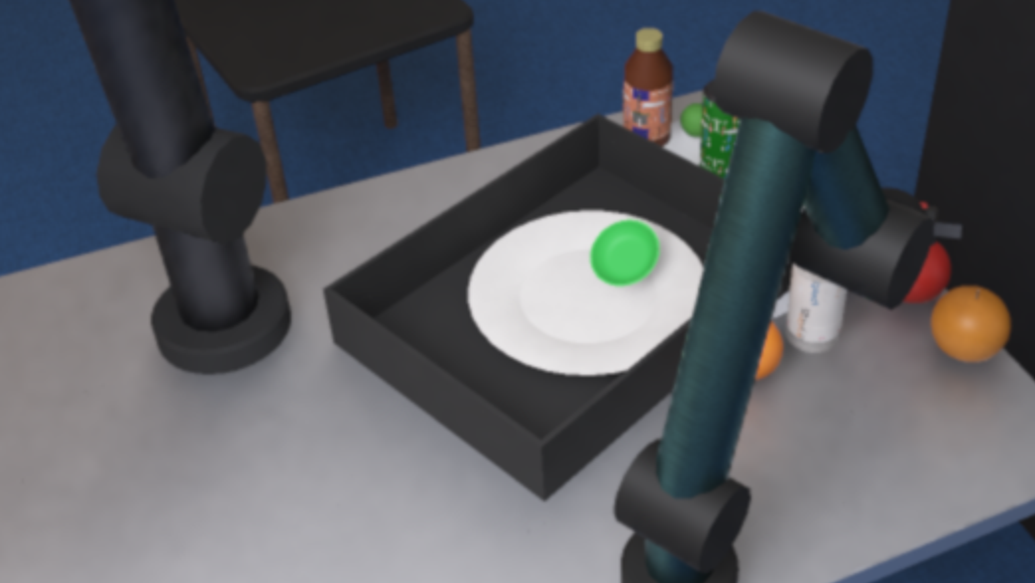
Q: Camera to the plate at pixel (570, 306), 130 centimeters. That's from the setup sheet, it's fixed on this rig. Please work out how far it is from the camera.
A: 130 centimeters
